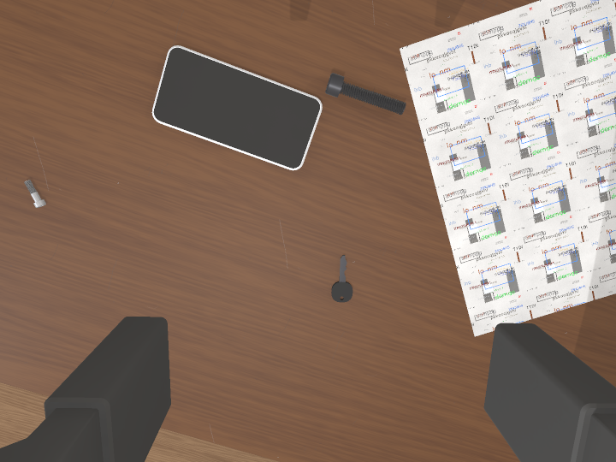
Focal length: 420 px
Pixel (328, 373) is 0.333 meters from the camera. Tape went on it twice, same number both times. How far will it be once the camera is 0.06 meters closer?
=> 0.273 meters
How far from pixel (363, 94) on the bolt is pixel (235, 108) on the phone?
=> 0.086 meters
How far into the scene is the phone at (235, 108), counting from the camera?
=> 0.282 meters
